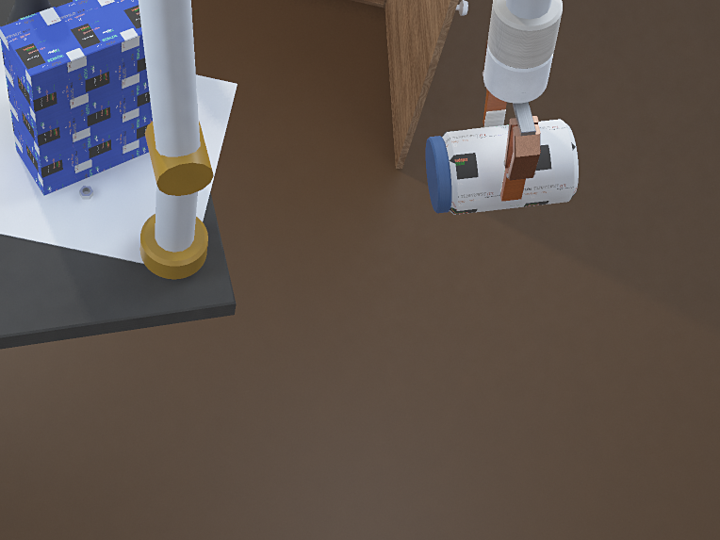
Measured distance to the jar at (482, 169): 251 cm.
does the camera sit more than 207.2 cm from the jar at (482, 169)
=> Yes
